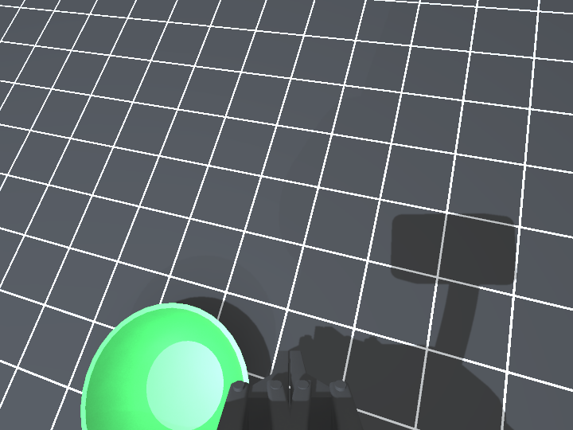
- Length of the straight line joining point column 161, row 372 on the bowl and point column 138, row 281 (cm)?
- 6.7 cm
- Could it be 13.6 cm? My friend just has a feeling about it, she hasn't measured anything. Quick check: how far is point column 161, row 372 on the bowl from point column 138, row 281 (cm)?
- 6.7 cm
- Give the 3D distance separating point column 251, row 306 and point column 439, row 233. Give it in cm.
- 14 cm
